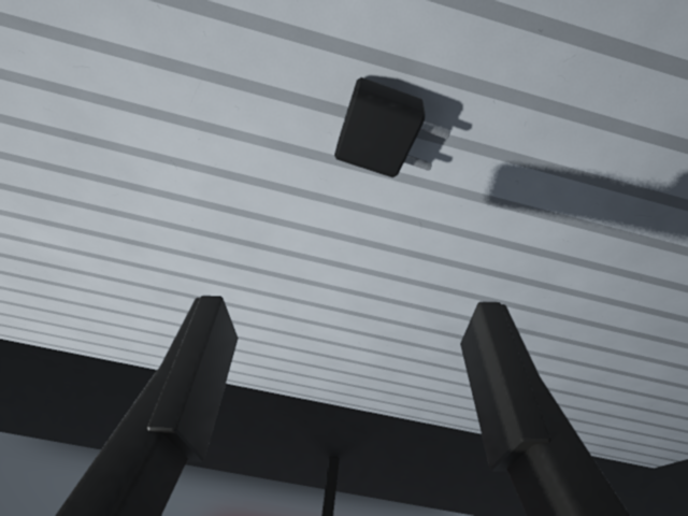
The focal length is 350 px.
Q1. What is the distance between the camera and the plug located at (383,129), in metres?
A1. Around 0.159 metres.

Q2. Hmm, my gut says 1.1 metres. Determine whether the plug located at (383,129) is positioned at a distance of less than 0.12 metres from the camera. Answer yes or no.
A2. no

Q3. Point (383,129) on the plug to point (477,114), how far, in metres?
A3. About 0.05 metres, straight-line.

